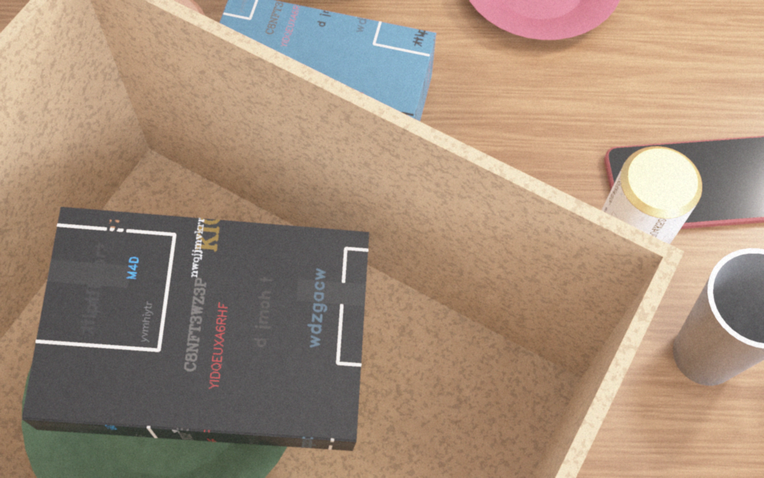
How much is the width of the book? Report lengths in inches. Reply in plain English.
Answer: Approximately 5.1 inches.
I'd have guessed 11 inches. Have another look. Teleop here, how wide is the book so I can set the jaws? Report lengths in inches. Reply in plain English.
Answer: My estimate is 5.1 inches.
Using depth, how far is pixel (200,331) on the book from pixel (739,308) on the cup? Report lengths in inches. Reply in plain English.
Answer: approx 15 inches
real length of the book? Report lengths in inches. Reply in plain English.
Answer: Around 7.2 inches, longest side.
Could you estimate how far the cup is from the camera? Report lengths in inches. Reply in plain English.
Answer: 27.3 inches from the camera.
